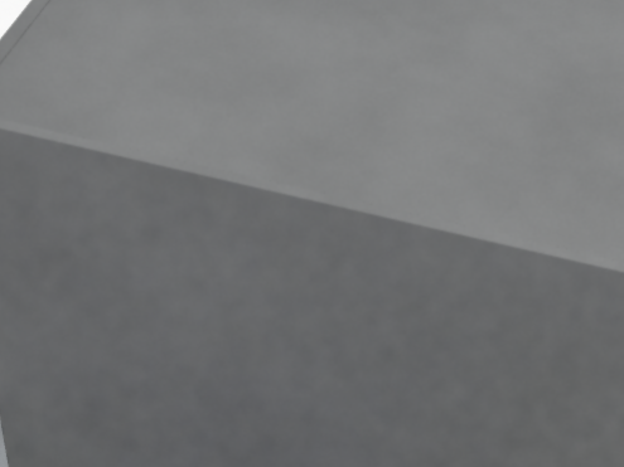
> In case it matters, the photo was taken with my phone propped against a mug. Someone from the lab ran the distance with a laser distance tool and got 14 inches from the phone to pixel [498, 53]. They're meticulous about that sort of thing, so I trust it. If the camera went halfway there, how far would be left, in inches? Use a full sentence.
Going by the figure you gave, it's 7 inches.
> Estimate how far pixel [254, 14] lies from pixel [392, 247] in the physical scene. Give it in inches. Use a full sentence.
As the crow flies, pixel [392, 247] to pixel [254, 14] is 3.9 inches.
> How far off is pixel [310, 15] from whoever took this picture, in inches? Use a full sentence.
The range from the camera to pixel [310, 15] is 14.3 inches.
